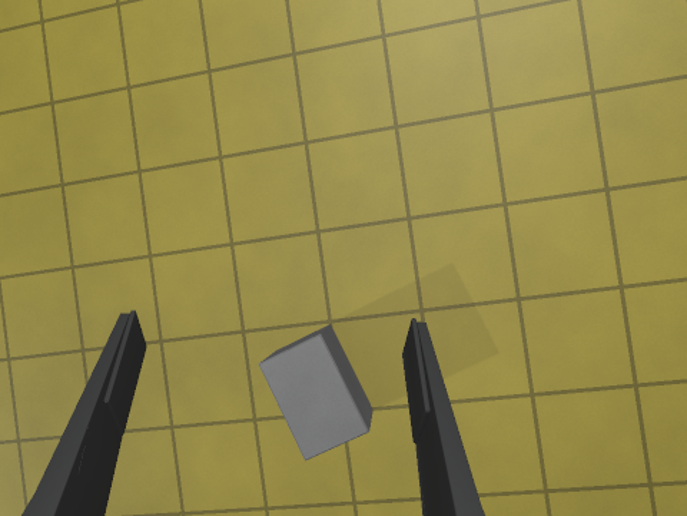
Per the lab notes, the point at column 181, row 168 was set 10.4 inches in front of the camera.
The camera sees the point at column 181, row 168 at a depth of 10.4 inches.
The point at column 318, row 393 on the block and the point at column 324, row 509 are 2.8 inches apart.
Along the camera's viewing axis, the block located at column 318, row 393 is 8.8 inches out.
